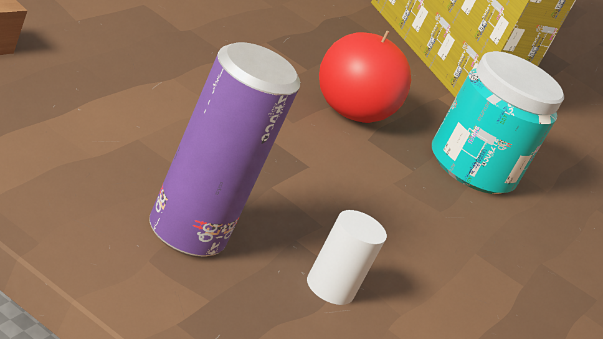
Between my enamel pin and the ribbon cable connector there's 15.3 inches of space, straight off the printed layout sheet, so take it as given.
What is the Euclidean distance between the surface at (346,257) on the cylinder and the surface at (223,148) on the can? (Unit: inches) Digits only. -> 4.4
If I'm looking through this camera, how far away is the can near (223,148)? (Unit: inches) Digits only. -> 28.2
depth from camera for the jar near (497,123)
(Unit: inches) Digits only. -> 37.9
